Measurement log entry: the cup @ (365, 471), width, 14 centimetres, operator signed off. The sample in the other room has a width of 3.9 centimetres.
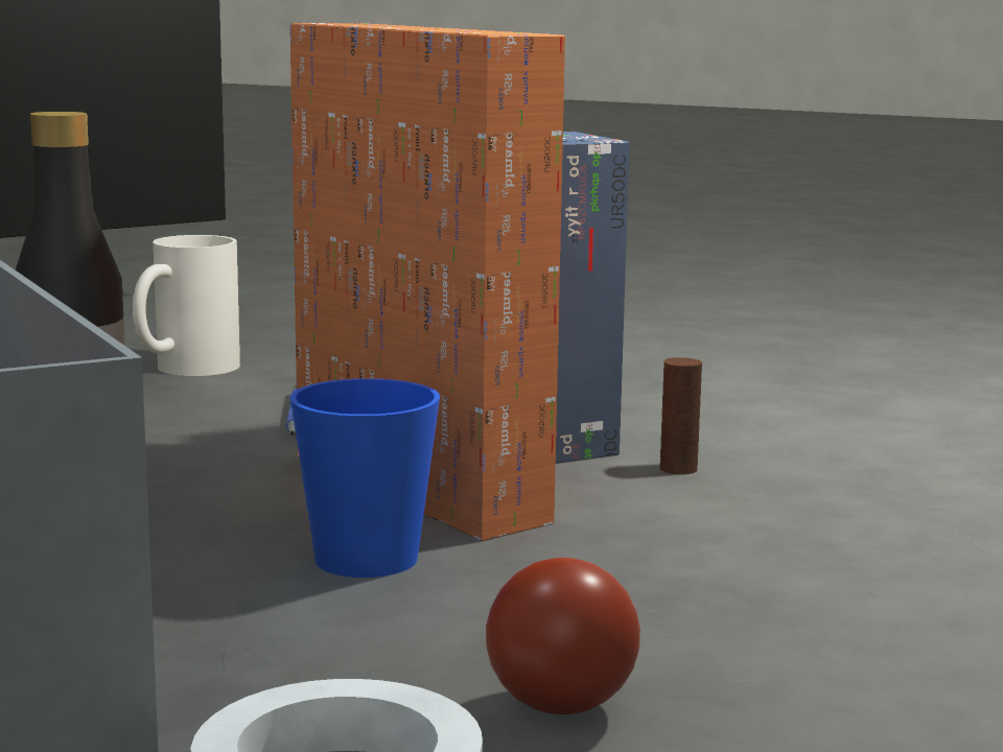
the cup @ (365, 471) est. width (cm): 14
